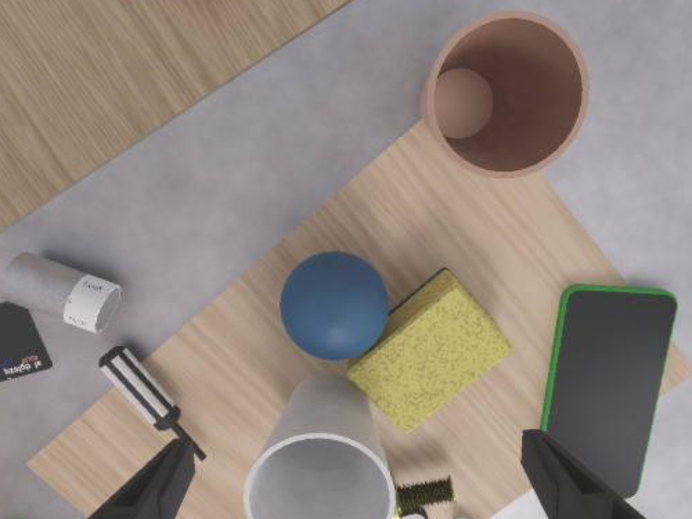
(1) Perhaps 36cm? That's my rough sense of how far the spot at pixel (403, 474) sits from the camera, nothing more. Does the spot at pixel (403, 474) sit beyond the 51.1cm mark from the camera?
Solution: No.
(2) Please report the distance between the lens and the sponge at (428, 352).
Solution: 33cm.
